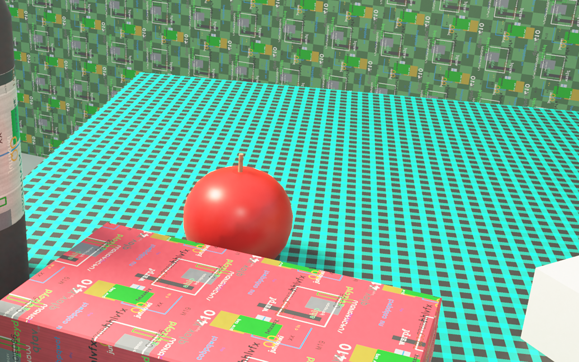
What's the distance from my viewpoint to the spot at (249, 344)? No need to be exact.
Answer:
30cm
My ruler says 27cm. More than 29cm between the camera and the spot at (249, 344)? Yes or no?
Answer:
no
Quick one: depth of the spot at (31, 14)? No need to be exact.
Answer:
254cm
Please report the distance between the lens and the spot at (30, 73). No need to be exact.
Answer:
262cm
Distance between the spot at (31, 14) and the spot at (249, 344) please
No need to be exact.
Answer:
250cm
